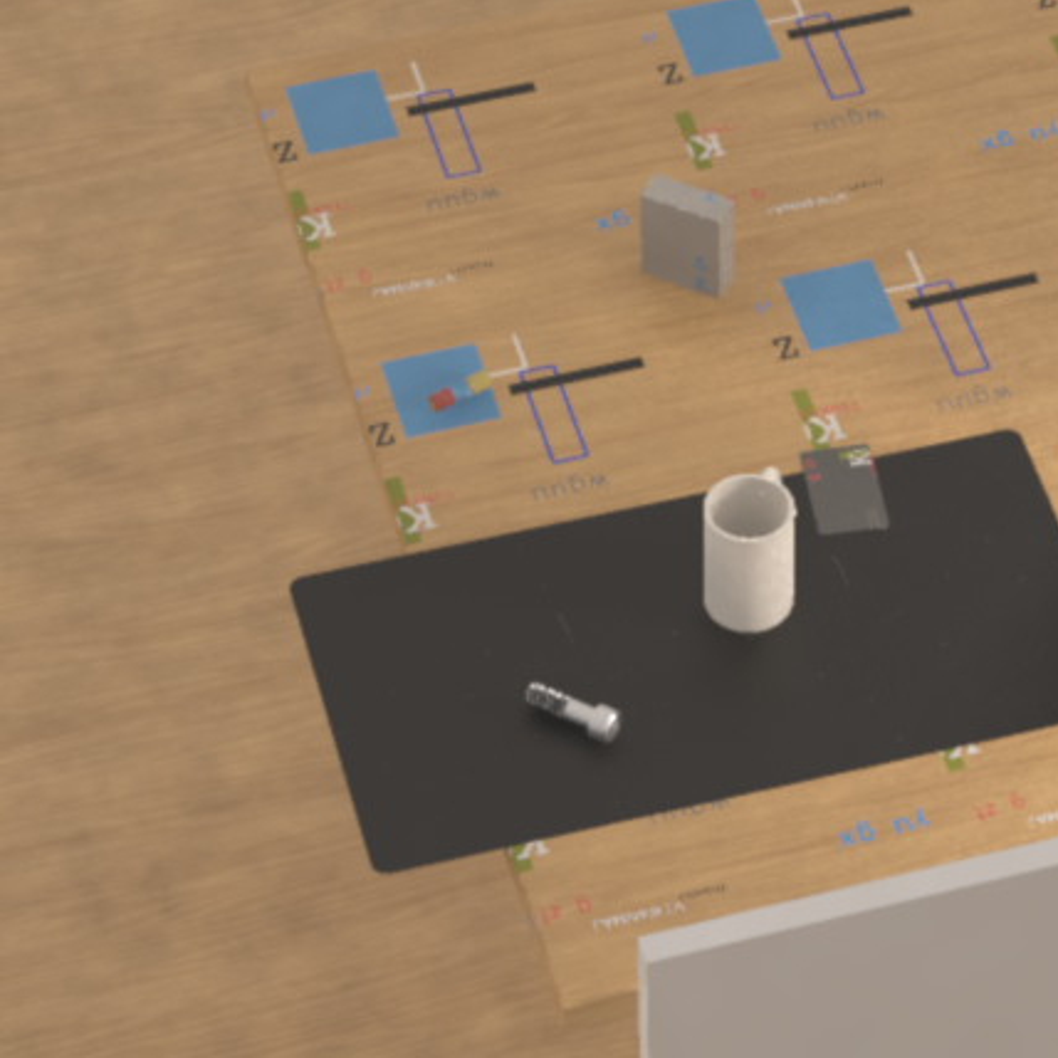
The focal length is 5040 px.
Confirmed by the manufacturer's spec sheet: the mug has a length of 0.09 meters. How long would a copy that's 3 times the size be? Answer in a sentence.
That comes to 0.27 meters.

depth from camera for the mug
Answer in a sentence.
It's 2.84 meters away.

